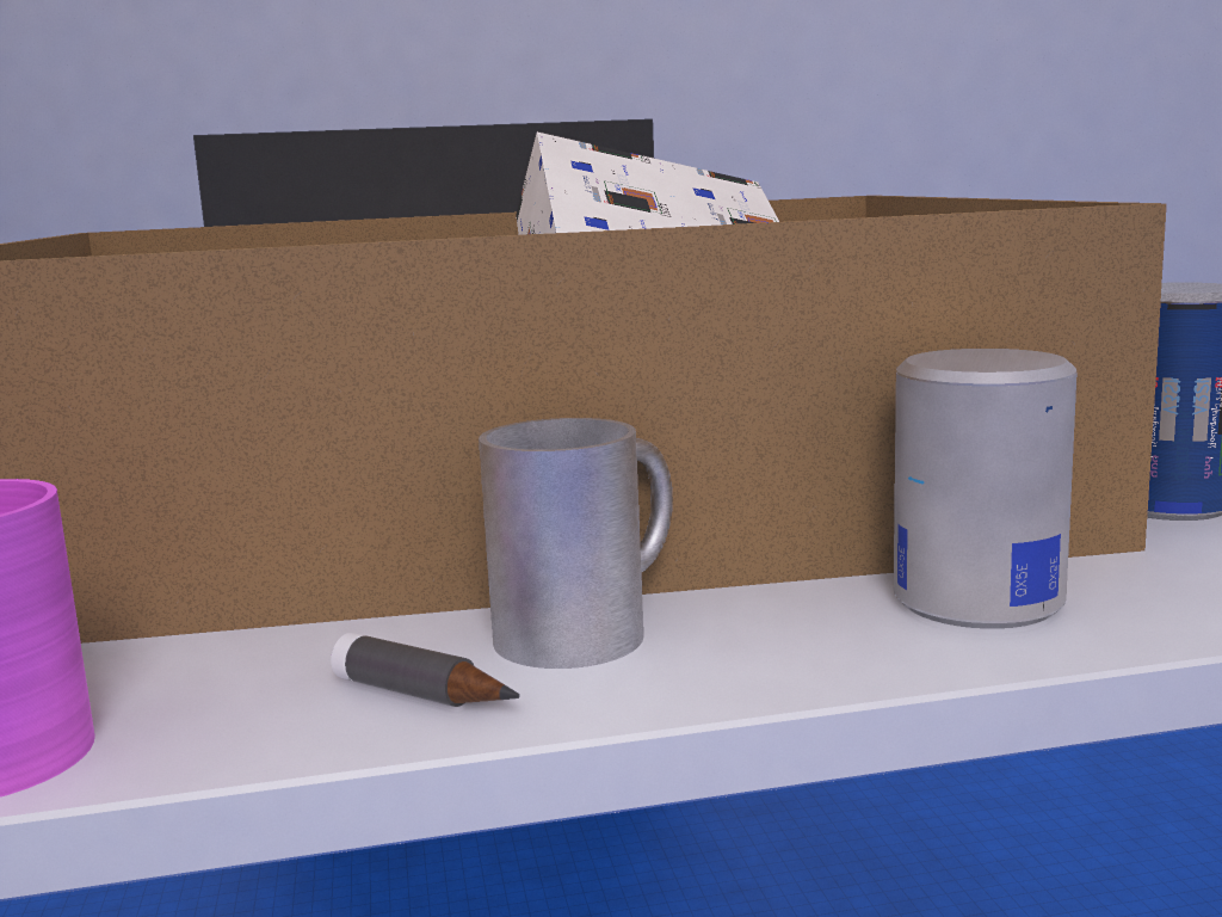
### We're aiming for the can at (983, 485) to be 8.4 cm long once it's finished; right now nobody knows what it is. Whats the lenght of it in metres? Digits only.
0.12

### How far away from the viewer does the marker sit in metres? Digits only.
0.454

